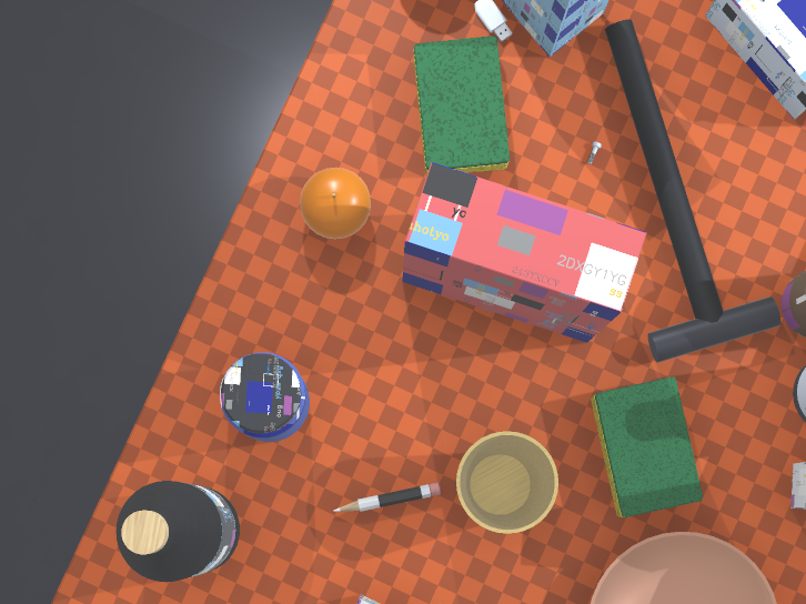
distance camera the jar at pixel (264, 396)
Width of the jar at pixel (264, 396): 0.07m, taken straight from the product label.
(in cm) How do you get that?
Physical span = 7.0 cm (as stated)
Edges: (232, 364), (296, 429)
Span in pixels = sqrt((296 - 232)^2 + (429 - 364)^2) = 91 px
Focal length ≈ 1610 px
Depth = focal length * physical span / span in pixels = 1610 * 7.0 / 91 = 123.8 cm
